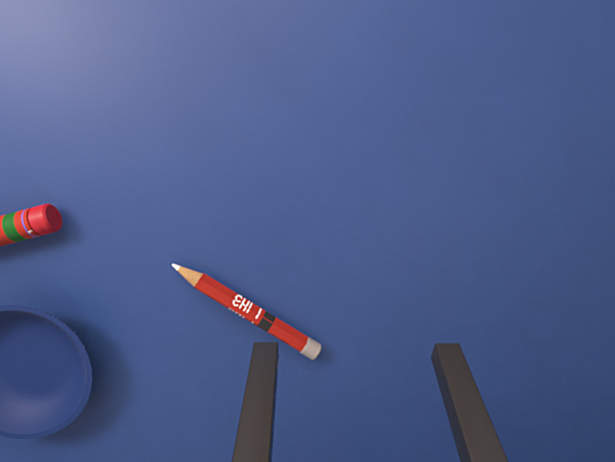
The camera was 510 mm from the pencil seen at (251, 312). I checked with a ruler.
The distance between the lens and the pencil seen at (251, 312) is 510 mm.
